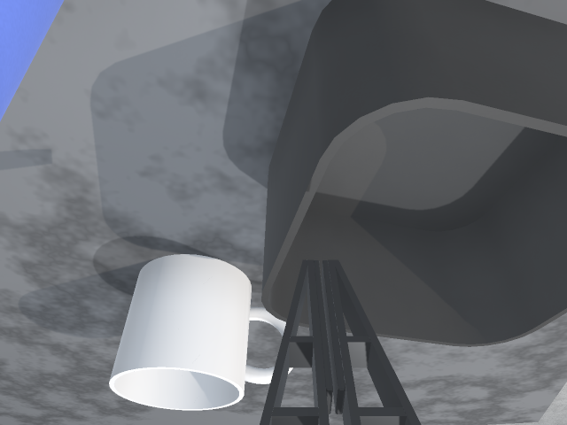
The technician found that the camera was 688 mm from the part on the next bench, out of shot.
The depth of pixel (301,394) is 521 mm.
